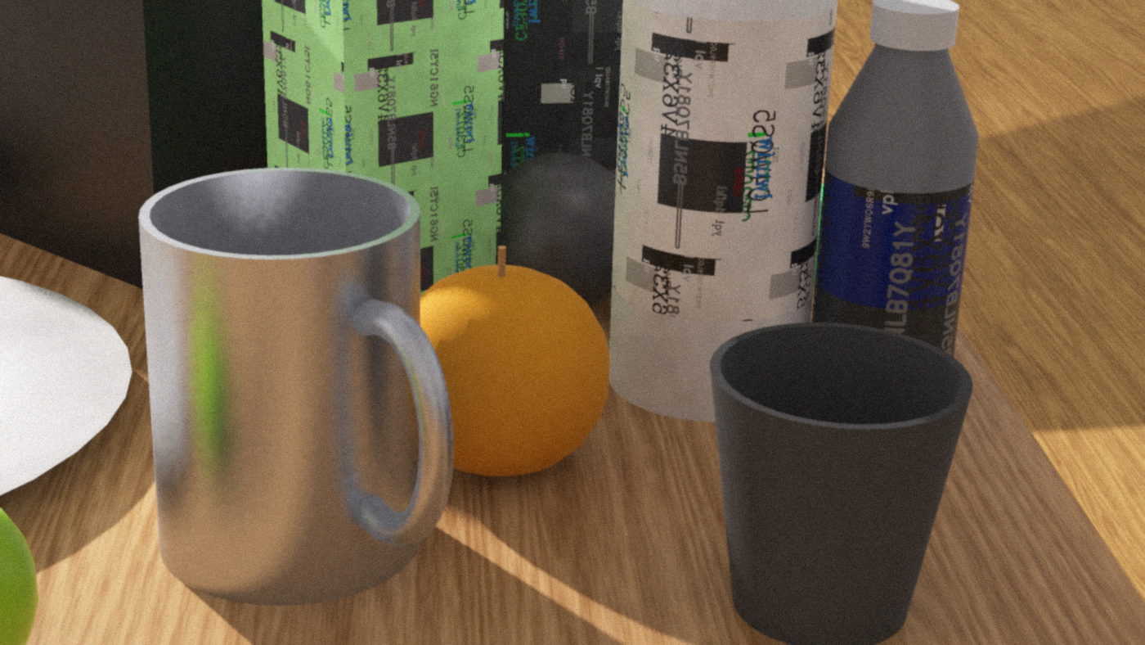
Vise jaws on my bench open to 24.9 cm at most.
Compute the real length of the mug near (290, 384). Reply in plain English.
Roughly 13.8 cm.

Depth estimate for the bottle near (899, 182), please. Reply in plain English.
About 66.3 cm.

